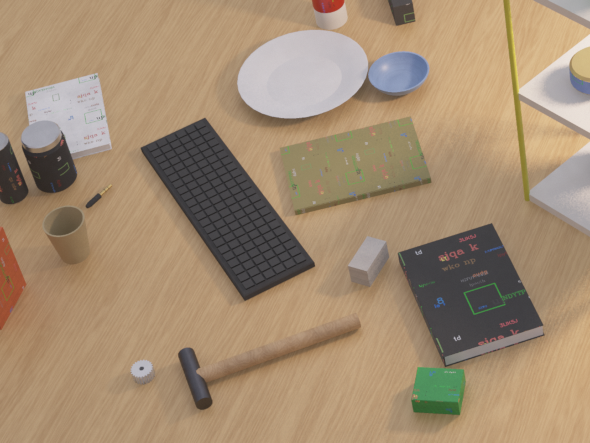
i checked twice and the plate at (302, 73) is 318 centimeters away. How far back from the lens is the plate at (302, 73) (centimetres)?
318
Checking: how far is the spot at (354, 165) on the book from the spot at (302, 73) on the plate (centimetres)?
28
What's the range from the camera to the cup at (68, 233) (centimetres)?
296
